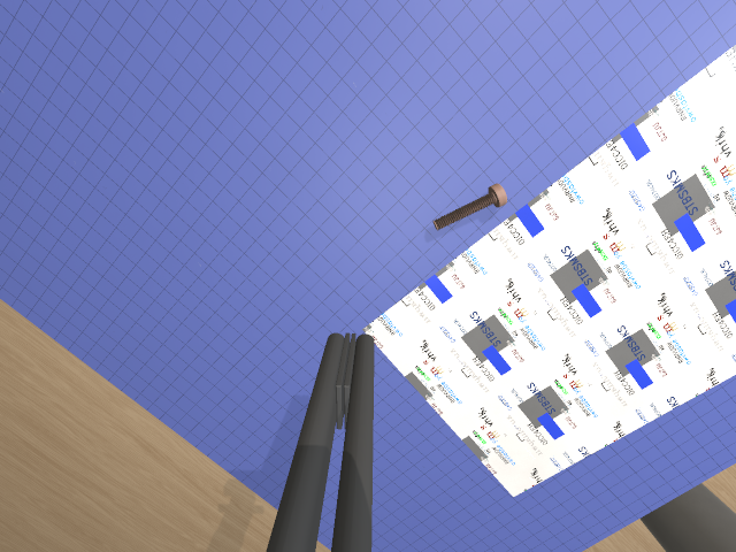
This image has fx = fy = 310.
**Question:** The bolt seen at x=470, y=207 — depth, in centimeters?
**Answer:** Depth: 20.3 cm.

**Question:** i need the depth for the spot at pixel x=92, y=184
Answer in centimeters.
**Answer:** 22 cm or so.

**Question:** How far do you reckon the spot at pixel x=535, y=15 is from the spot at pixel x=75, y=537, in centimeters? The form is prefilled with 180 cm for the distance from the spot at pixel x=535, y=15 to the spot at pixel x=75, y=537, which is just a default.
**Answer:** 254.5 cm

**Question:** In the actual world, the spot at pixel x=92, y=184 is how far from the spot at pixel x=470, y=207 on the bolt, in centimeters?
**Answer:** Around 26.7 cm.

